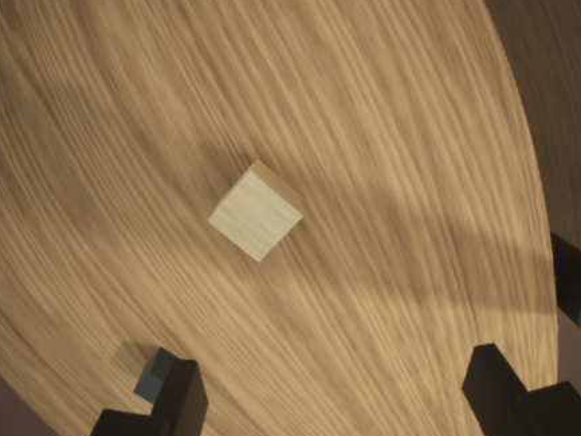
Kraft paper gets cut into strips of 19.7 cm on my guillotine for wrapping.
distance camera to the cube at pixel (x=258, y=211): 24.8 cm
